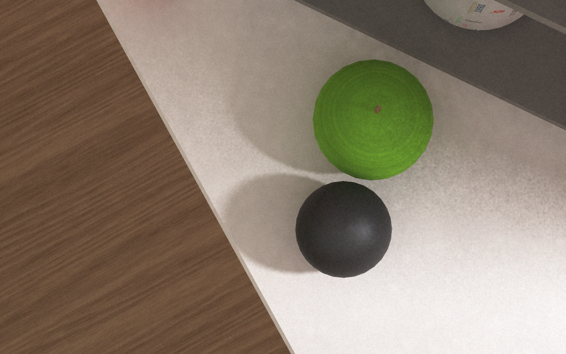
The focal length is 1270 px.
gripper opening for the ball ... 1.9 in
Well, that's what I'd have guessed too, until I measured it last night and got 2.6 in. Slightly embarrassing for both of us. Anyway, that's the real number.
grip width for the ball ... 2.6 in
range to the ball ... 33.8 in
